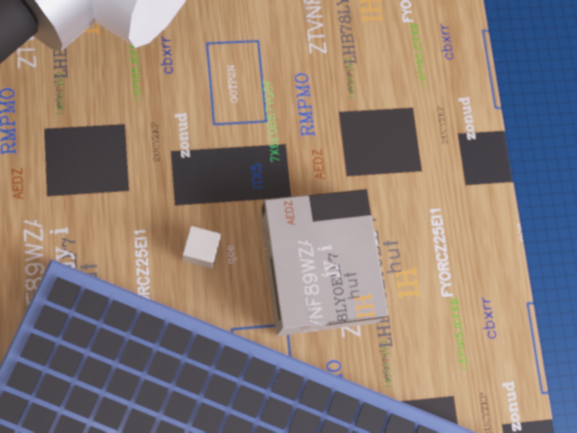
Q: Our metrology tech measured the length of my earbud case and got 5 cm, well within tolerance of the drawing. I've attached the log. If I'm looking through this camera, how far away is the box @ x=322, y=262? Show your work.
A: Actual span ≈ 7.0 cm
Edges: (268, 268), (377, 253)
Span in the image = √((377 − 268)² + (268 − 253)²) = 110 px
Focal length ≈ 930 px
Distance from the camera = focal length × actual span ÷ span in the image = 930 × 7.0 ÷ 110 = 59.2 cm
